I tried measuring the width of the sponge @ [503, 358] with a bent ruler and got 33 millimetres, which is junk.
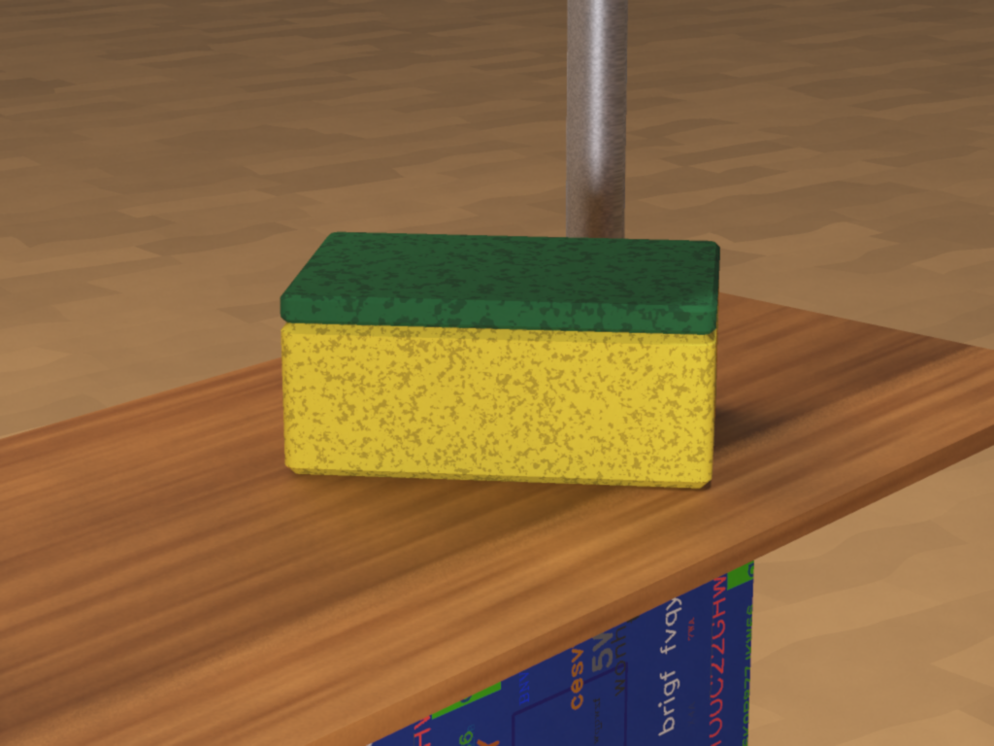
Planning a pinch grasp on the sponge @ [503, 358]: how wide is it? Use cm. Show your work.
Depth ≈ 45.4 cm
Endpoints: (282, 352), (717, 364)
Size in pixels = sqrt((717 - 282)^2 + (364 - 352)^2) = 435 px
Focal length ≈ 2220 px
True size = depth * size in pixels / focal length = 45.4 * 435 / 2220 = 8.9 cm
